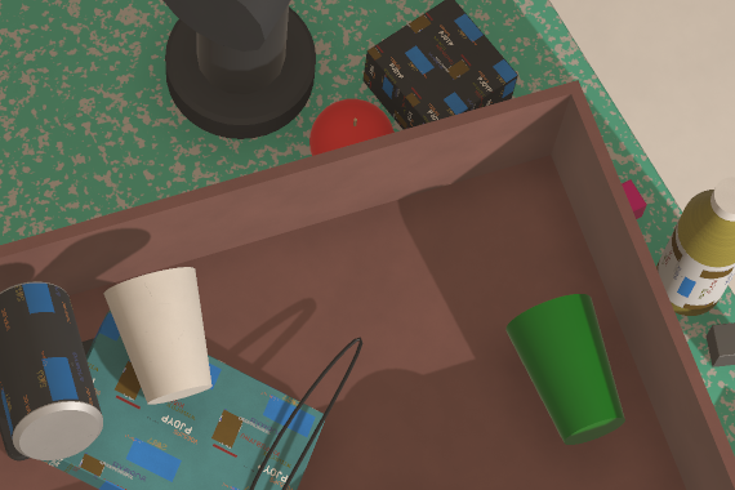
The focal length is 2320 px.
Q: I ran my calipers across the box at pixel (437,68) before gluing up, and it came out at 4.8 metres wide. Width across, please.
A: 4.8 metres can't be right. It looks like about 0.1 metres.
